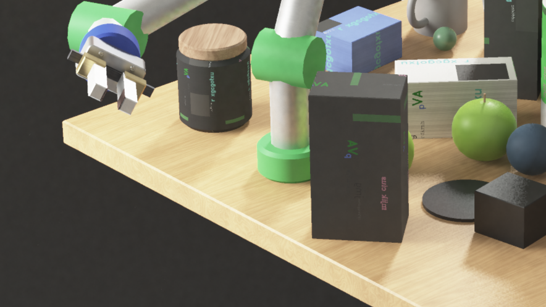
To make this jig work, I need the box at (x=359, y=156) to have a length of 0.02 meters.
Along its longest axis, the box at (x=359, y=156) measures 0.17 meters.
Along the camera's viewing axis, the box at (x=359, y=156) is 2.64 meters out.
